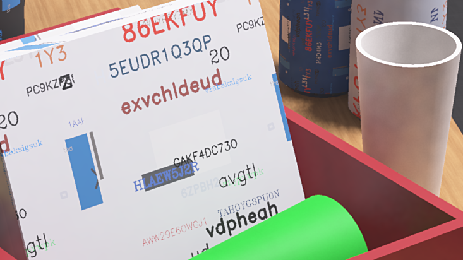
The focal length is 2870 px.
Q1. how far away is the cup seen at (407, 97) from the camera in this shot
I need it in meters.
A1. 1.83m

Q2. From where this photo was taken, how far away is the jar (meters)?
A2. 2.01m

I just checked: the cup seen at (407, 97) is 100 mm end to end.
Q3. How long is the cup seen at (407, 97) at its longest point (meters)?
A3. 0.1m

